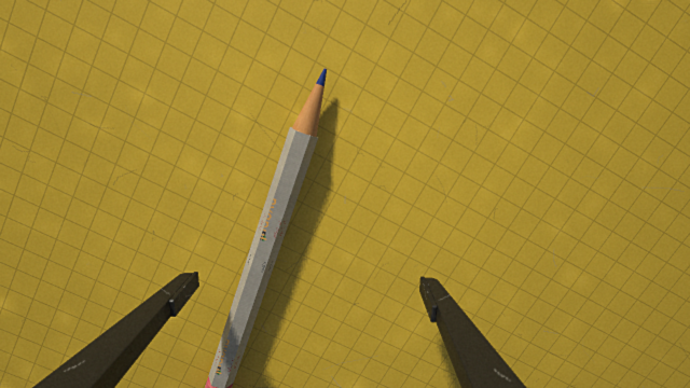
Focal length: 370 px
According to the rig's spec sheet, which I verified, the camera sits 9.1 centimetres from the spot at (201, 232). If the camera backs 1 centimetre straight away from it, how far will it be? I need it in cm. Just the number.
10.1
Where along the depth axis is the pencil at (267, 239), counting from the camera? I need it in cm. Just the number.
8.5
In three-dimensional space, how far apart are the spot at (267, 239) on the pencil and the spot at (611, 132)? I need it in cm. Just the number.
8.6
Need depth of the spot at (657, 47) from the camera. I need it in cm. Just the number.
8.4
